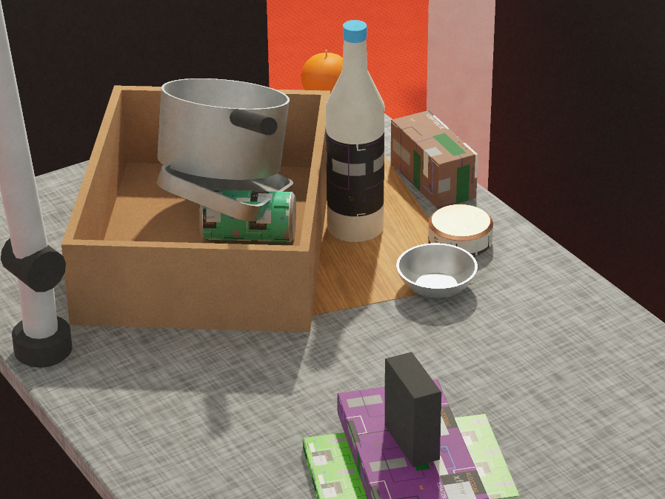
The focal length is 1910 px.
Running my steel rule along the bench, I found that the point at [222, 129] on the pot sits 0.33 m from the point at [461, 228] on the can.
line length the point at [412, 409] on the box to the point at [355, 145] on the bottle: 0.5 m
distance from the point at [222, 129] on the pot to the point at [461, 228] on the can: 0.33 m
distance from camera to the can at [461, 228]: 2.44 m
